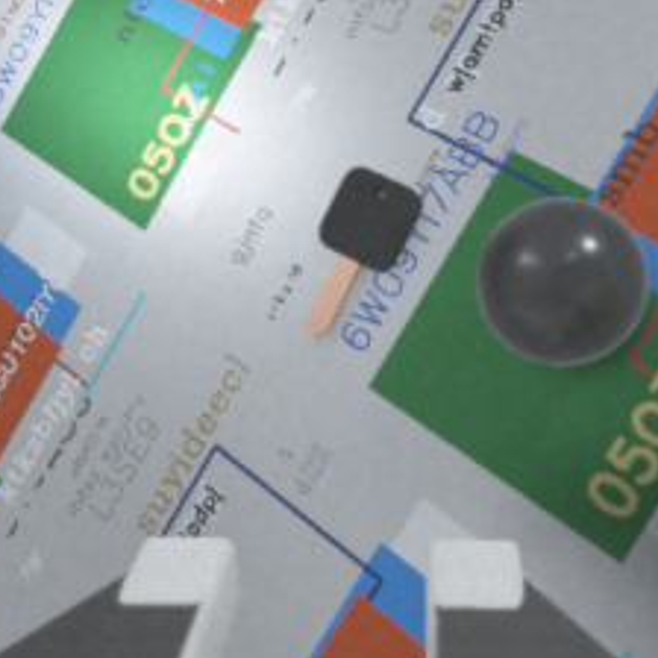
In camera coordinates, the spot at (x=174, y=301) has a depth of 239 millimetres.
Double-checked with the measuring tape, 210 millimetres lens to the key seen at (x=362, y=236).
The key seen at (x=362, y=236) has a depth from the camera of 210 millimetres.
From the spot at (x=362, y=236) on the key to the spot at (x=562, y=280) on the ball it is 75 millimetres.
